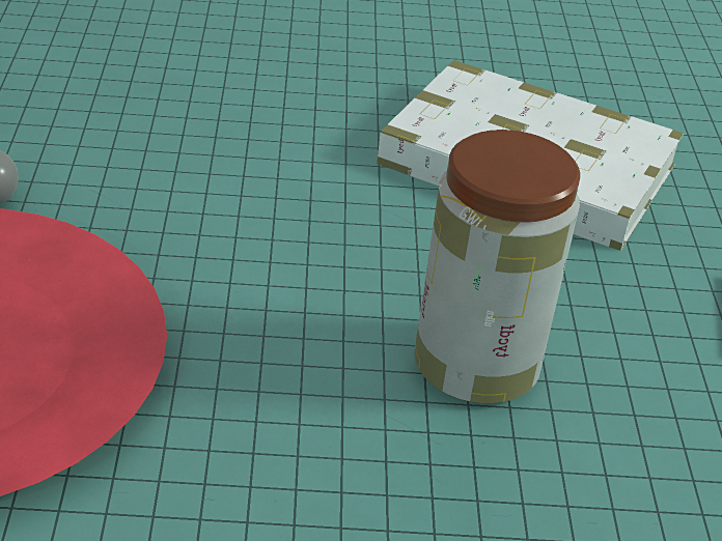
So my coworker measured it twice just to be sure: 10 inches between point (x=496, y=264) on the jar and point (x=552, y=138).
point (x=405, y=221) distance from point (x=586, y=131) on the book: 5.9 inches
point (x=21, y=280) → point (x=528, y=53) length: 18 inches
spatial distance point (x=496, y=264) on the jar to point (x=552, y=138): 10 inches
